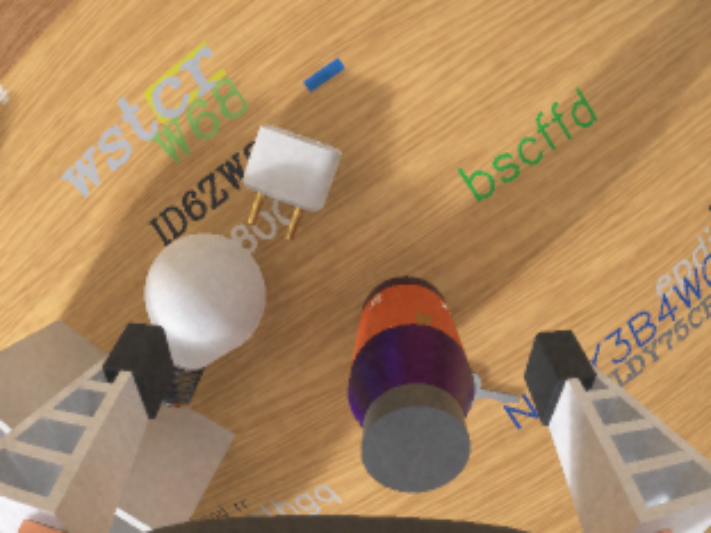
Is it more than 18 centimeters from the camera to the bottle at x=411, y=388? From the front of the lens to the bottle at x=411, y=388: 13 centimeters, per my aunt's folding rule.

no

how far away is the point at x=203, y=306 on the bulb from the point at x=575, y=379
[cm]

~13.7 centimeters

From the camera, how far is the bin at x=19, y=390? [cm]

~18.4 centimeters

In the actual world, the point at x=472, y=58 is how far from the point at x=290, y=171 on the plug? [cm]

~10 centimeters

